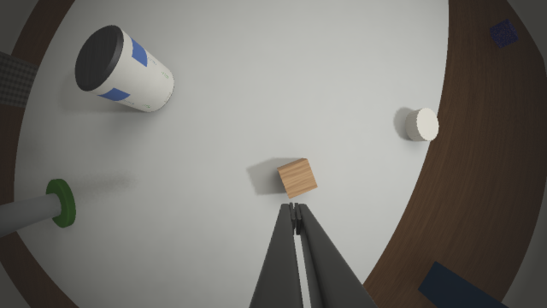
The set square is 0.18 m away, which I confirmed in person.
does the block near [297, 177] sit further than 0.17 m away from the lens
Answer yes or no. Yes.
